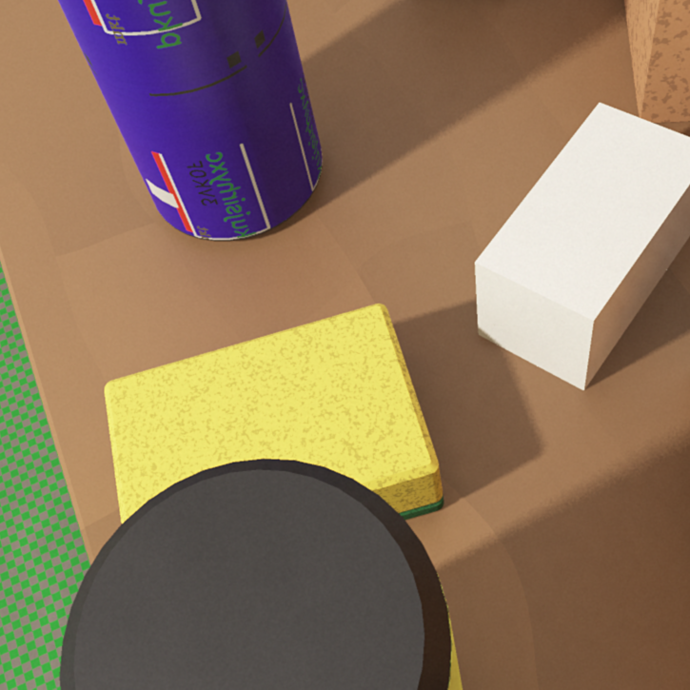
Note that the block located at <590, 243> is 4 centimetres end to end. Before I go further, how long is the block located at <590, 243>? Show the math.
Real span ~ 4.0 cm, as given
There's nothing to calculate: the length is 4.0 cm.
